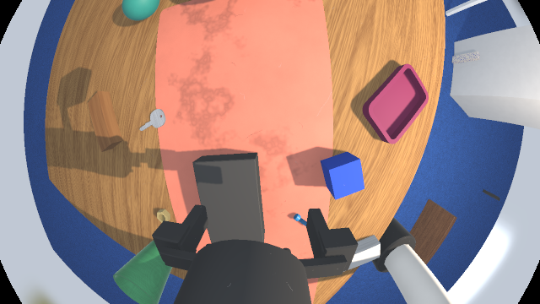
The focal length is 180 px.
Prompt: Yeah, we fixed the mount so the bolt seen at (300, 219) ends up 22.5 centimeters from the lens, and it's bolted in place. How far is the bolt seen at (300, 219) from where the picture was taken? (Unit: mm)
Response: 225

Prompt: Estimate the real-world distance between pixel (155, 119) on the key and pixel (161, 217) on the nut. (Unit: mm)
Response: 149

